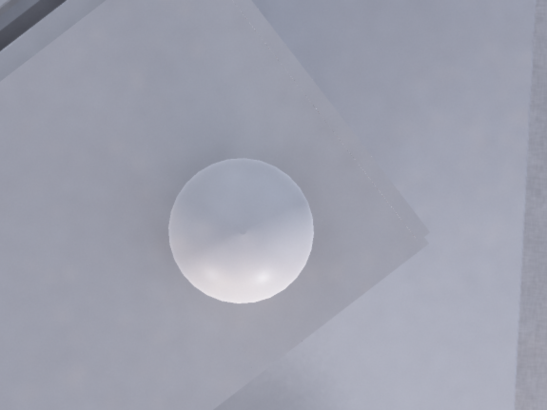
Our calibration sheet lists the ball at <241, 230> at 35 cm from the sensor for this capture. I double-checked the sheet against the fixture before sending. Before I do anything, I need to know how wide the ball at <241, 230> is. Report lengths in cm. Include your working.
Depth ≈ 35.0 cm (given)
Endpoints: (190, 179), (291, 281)
Size in the image = sqrt((291 - 190)^2 + (281 - 179)^2) = 144 px
Focal length ≈ 1250 px
Real size = depth * size in the image / focal length = 35.0 * 144 / 1250 = 4.0 cm
